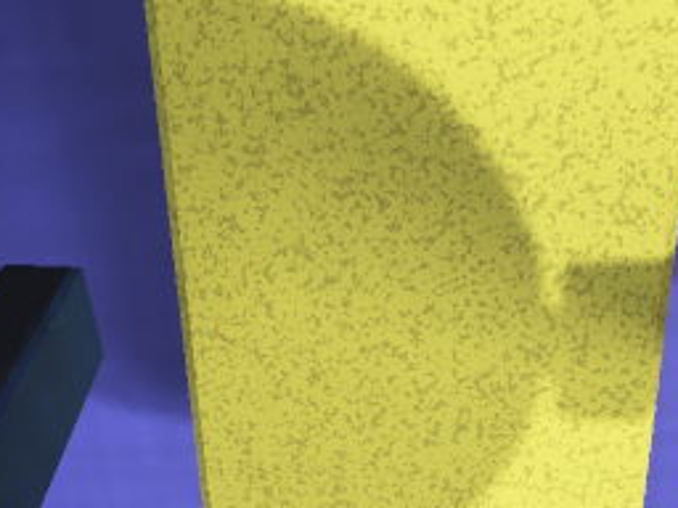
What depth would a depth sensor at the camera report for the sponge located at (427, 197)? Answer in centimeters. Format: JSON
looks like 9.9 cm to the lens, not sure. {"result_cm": 8.1}
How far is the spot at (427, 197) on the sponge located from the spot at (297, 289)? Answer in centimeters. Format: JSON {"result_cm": 2.1}
